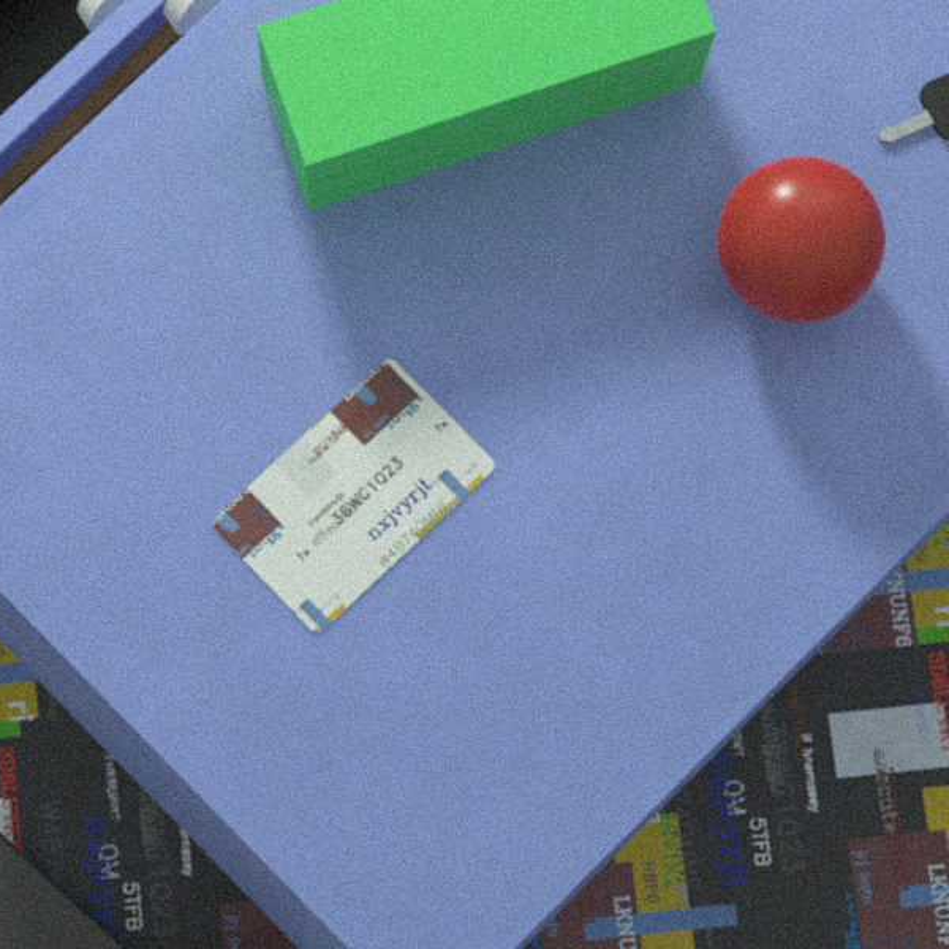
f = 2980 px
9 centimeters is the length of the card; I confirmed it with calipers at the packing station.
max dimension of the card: 9 centimeters
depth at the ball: 103.5 centimeters
